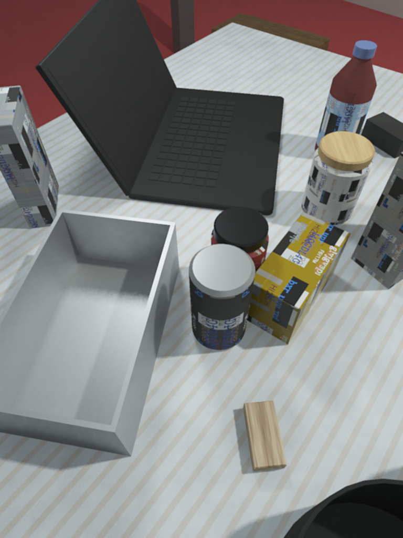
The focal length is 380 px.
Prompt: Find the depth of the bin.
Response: 18.5 in or so.

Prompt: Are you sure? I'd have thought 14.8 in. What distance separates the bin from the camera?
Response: It's 18.5 in away.

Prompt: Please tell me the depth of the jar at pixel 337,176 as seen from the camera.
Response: Roughly 19.8 in from the viewpoint.

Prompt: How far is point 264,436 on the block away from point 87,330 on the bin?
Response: 9.4 in

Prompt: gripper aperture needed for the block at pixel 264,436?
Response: It's about 1.3 in across.

